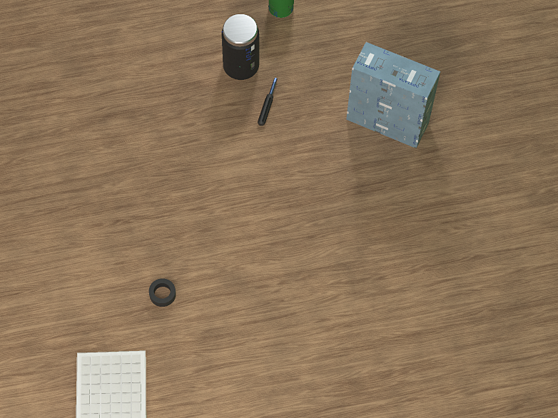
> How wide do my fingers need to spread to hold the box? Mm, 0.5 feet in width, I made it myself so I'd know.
0.5 feet.
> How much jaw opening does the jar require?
About 0.2 feet.
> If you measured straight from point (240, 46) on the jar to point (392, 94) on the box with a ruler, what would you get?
About 1 foot.
